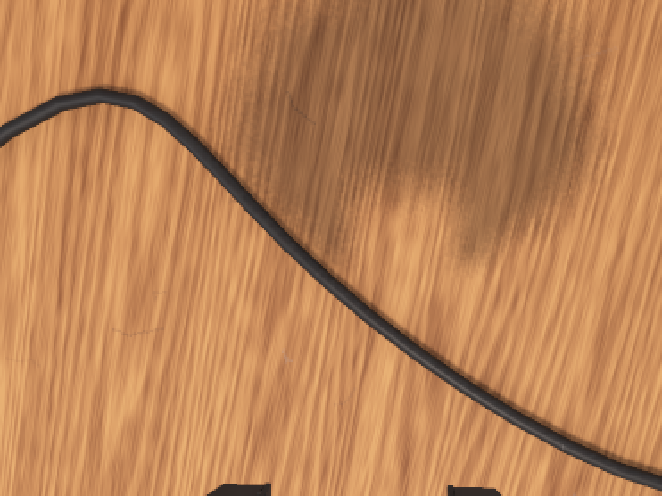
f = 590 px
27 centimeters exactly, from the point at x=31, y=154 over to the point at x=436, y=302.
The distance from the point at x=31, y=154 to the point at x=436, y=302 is 27 centimeters.
